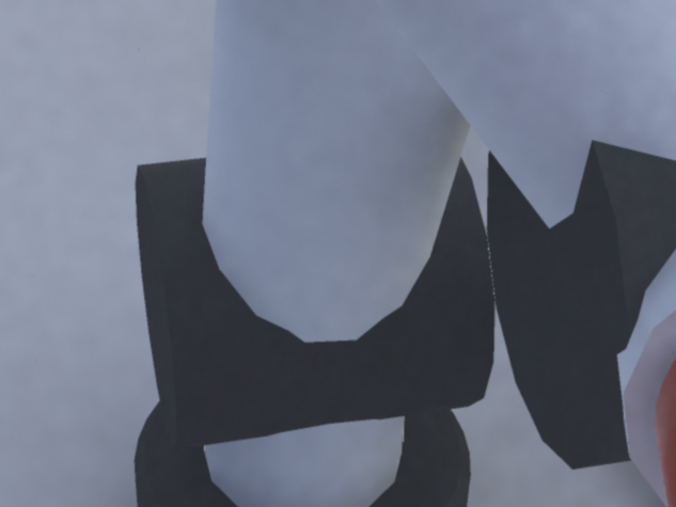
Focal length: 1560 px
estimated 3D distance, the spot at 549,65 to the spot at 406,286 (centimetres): 16
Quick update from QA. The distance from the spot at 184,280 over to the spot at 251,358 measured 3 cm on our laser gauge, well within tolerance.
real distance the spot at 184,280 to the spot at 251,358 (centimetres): 3
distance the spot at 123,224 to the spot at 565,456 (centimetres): 37
